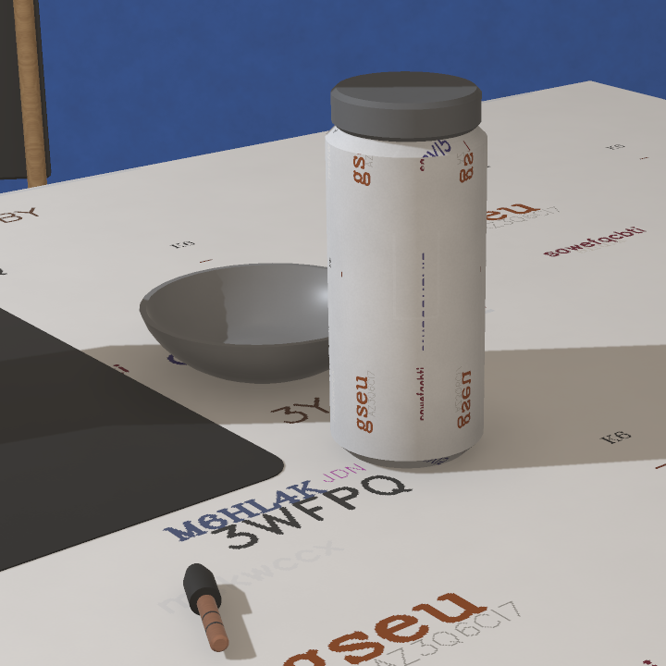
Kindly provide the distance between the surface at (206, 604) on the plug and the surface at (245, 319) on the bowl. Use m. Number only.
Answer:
0.28
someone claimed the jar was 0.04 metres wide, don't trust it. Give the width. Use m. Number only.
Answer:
0.06
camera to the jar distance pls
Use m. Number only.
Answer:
0.7
